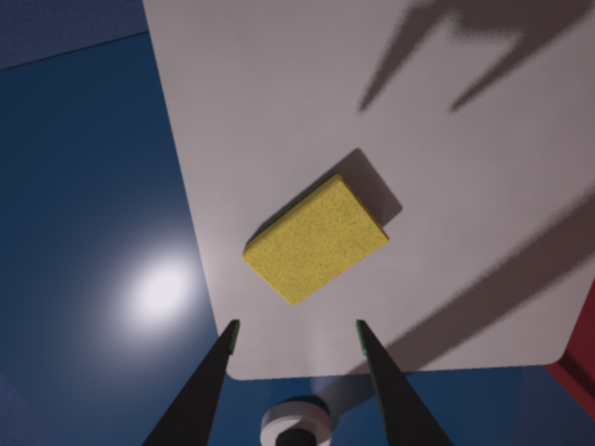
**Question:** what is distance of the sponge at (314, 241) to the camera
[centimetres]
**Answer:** 23.9 centimeters.

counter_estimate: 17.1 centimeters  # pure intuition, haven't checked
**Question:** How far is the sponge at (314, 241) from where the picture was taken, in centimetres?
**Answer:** 23.9 centimeters.

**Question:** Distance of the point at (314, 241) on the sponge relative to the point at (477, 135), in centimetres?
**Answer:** 15.9 centimeters.

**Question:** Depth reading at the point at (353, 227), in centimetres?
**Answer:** 23.4 centimeters.

